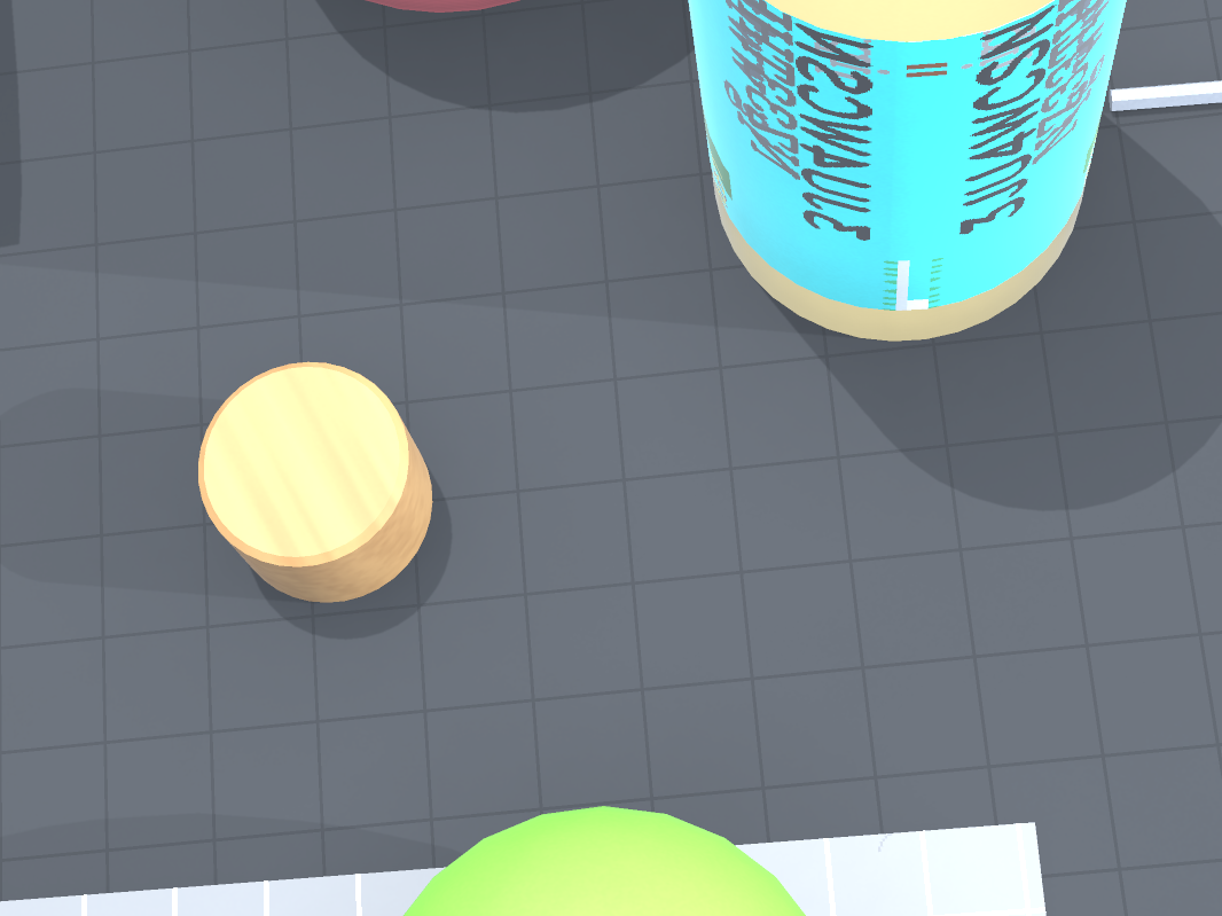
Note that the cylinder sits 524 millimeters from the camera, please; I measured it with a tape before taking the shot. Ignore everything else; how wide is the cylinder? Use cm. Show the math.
Depth = 52.4 cm, as given
Edges: (228, 541), (404, 424)
Span in pixels = √((404 - 228)² + (541 - 424)²) = 211 px
Focal length ≈ 2450 px
True span = depth · span in pixels / focal length = 52.4 · 211 / 2450 = 4.5 cm
